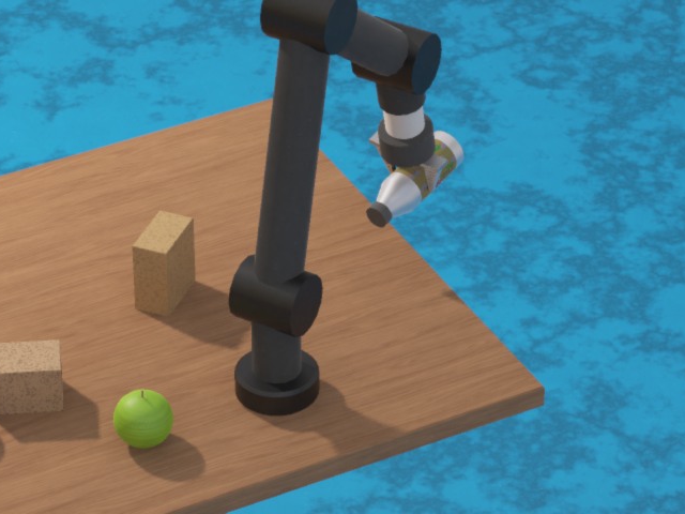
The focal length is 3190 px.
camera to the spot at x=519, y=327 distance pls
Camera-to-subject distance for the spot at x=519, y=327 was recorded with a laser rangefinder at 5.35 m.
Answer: 5.35 m
